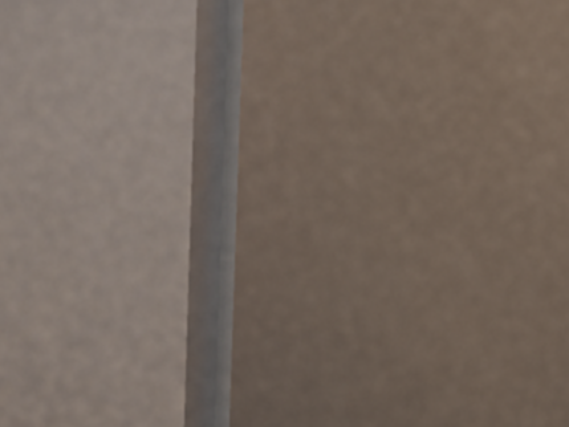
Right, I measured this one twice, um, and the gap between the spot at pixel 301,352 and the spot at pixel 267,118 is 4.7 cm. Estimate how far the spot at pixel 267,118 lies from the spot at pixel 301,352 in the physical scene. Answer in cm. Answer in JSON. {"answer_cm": 4.7}
